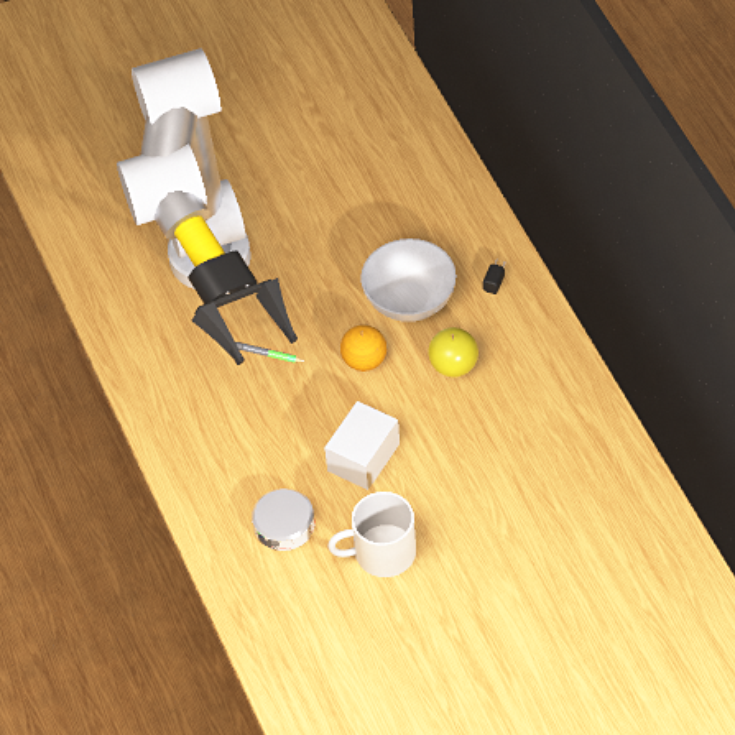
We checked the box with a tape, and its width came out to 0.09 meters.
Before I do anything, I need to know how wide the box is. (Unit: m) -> 0.09
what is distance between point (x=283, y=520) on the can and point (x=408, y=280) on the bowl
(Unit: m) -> 0.51
